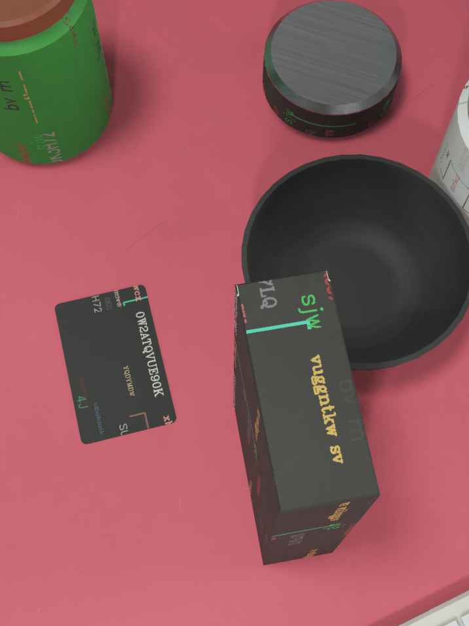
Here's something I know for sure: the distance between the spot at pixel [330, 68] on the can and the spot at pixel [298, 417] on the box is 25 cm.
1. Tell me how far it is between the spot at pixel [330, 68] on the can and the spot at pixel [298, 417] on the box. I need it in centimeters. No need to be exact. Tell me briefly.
From what you told me, 25 cm.
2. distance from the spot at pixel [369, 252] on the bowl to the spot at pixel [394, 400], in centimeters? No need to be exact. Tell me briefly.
It comes to 8 cm.
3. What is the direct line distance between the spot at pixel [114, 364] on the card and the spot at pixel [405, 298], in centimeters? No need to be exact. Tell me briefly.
I get 15 cm.
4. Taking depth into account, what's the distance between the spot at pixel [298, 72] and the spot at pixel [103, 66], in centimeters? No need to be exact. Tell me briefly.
I get 10 cm.
